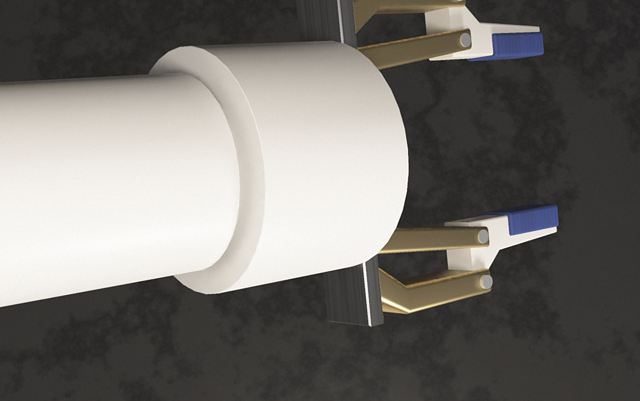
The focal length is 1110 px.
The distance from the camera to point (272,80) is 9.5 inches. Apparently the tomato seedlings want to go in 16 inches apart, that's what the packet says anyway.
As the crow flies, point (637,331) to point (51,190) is 40.7 inches.
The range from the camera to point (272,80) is 9.5 inches.
